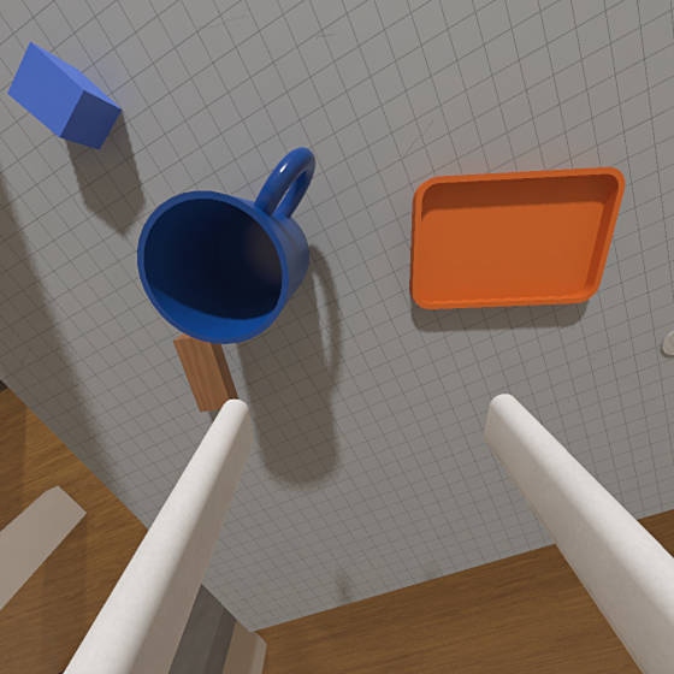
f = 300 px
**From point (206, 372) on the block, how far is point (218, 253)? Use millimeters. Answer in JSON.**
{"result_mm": 95}

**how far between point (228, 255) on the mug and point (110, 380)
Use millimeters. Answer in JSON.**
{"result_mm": 161}

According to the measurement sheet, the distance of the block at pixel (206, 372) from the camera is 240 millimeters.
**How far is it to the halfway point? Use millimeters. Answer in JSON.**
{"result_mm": 120}

